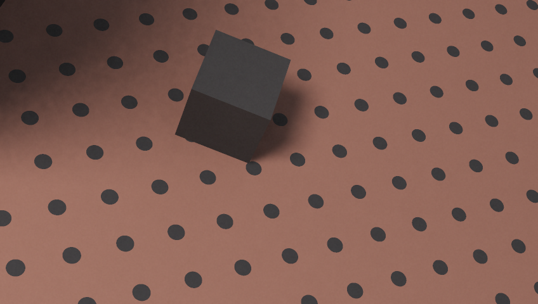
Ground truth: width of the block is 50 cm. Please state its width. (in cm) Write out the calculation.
50 cm can't be right, so I'll go by the picture.
Distance ~ 56.4 cm
Endpoints: (194, 81), (272, 112)
Size in pixels = sqrt((272 - 194)**2 + (112 - 81)**2) = 84 px
Focal length ~ 950 px
True size = distance * size in pixels / focal length = 56.4 * 84 / 950 = 5.0 cm
